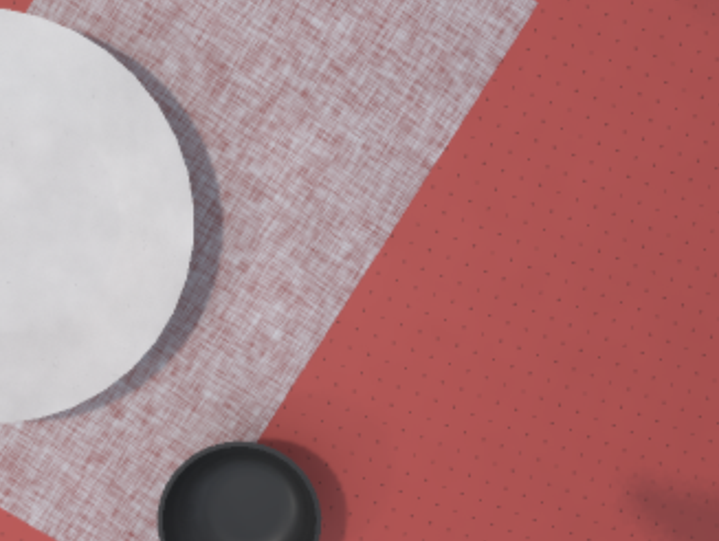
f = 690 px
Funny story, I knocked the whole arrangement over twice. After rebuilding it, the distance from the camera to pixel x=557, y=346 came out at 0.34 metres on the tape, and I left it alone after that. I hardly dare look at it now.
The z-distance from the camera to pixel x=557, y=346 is 0.34 metres.
